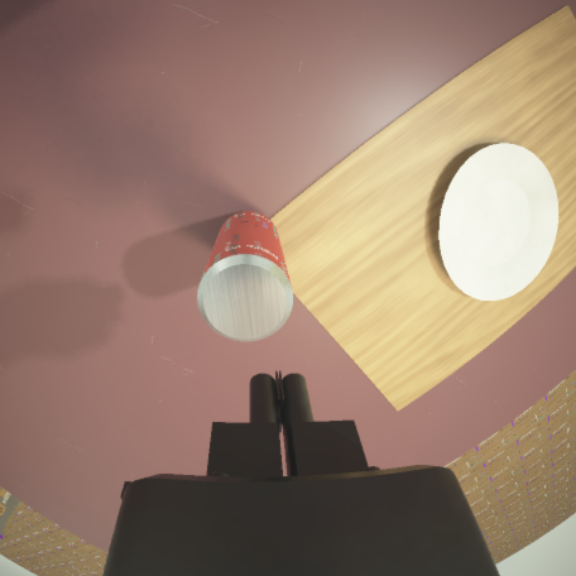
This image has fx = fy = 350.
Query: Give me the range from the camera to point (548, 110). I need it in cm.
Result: 27.3 cm
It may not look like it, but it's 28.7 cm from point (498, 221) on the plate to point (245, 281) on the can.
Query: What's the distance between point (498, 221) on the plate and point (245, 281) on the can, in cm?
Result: 28.7 cm
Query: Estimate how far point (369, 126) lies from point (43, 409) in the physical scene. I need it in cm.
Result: 51.5 cm
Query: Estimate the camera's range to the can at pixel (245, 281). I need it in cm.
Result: 18 cm
